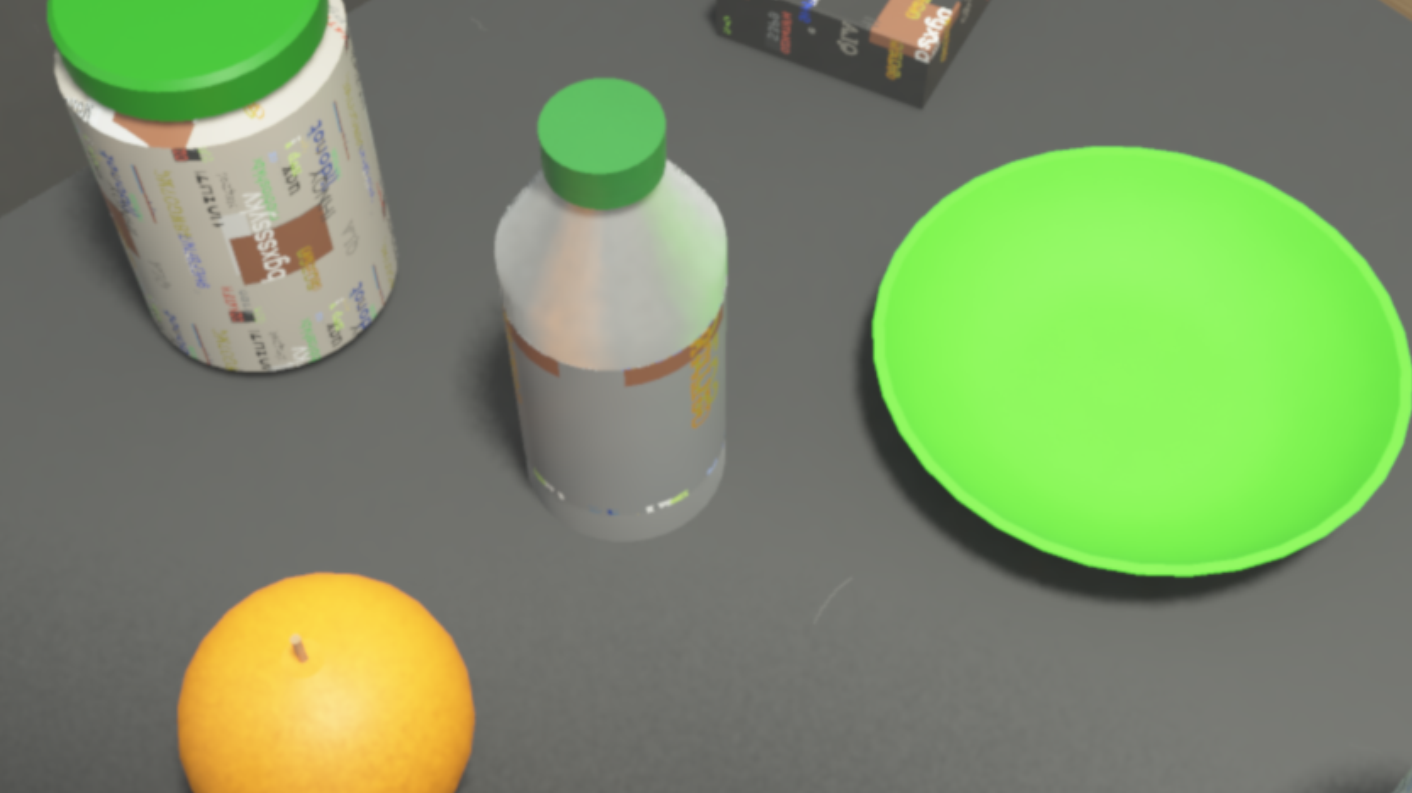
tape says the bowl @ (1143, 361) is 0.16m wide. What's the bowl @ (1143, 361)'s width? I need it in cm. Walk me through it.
Real size = 16.0 cm (your figure)
No estimate is needed, so the answer is 16.0 cm.
